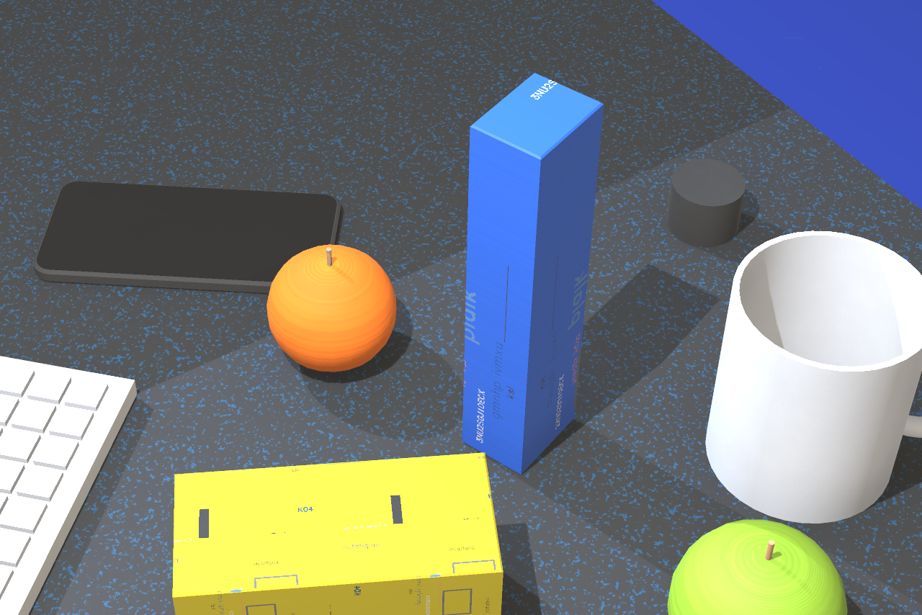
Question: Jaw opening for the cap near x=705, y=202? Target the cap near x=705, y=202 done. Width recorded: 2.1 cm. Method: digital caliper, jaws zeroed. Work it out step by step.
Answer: True size ≈ 2.1 cm, as given
So the width is 2.1 cm.
